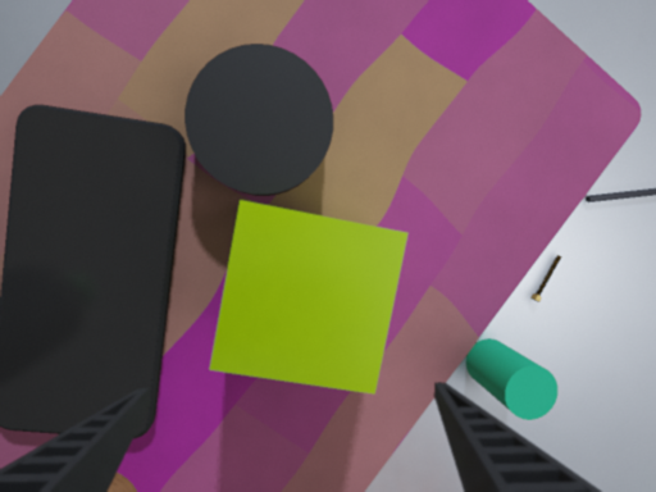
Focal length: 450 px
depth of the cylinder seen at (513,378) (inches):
7.4
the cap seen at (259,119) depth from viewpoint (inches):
7
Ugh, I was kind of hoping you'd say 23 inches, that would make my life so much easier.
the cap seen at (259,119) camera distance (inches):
7
